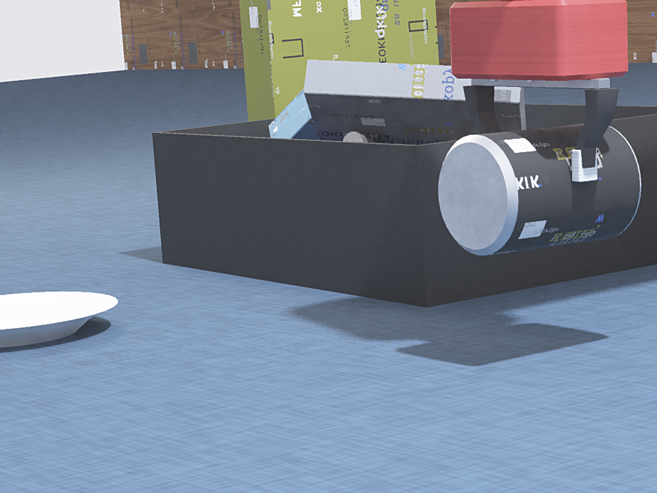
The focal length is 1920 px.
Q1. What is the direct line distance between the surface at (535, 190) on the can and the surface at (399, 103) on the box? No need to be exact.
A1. Roughly 44 cm in a straight line.

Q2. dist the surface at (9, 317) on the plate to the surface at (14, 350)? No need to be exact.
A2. Looks like 12 cm.

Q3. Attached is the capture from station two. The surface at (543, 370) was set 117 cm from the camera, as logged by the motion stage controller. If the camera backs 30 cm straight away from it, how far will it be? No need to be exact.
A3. Going by the figure you gave, it's 147 cm.

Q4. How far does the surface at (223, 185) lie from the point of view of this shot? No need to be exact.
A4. That's 164 cm.

